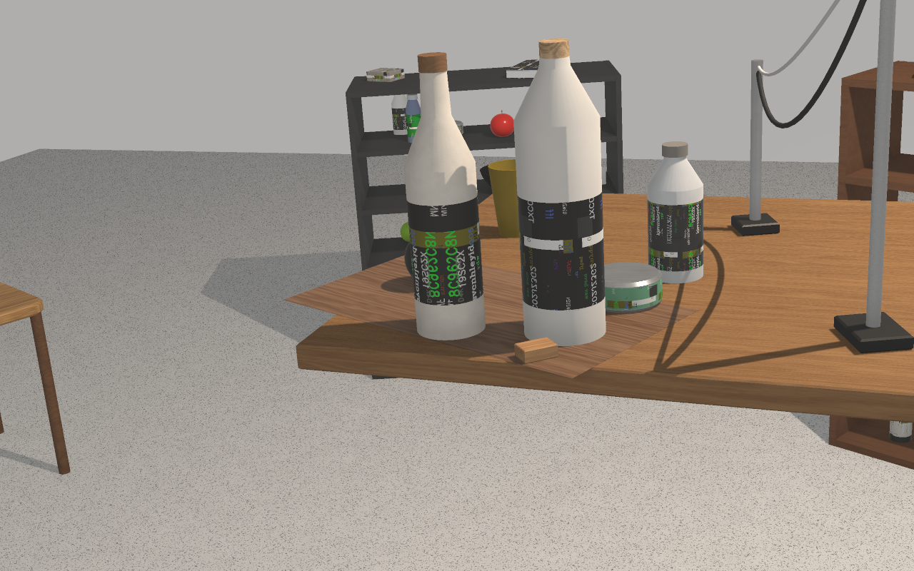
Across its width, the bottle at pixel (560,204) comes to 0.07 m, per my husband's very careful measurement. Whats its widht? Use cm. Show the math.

Actual size = 7.0 cm (from the question)
So the width is 7.0 cm.
